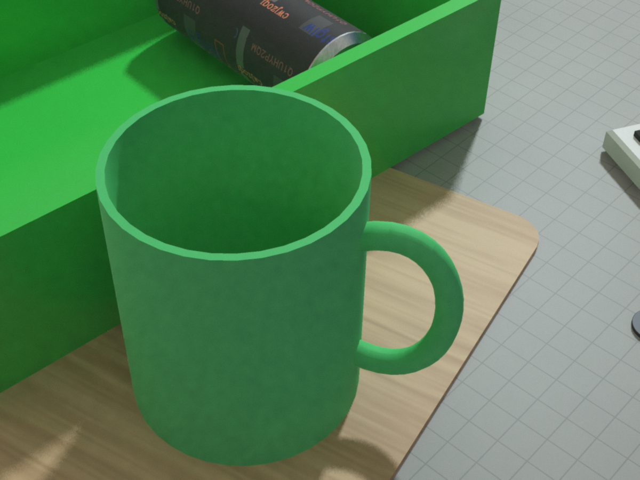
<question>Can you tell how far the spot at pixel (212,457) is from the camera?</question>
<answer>378 millimeters</answer>
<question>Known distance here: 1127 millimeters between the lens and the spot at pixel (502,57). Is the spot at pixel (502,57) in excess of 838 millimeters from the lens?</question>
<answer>yes</answer>
